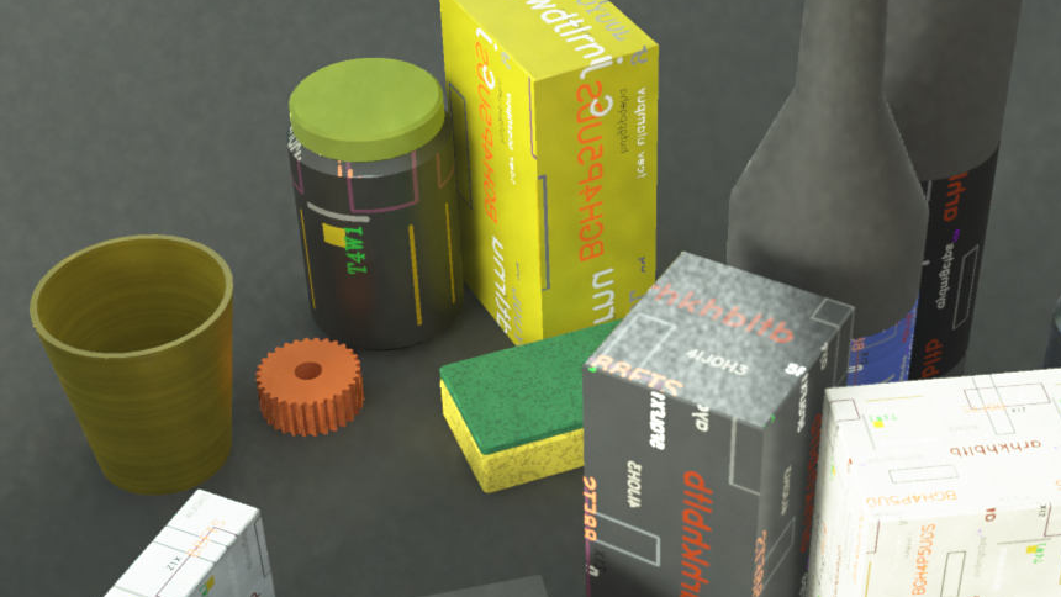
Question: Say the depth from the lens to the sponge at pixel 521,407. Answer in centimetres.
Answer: Close to 84.7 cm.

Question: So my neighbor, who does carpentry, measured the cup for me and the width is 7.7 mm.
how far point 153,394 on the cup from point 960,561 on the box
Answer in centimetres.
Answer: My estimate is 37.5 cm.

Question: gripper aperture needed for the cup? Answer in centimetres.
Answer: I think there's been a mix-up: it looks like 7.7 cm, not 7.7 mm.

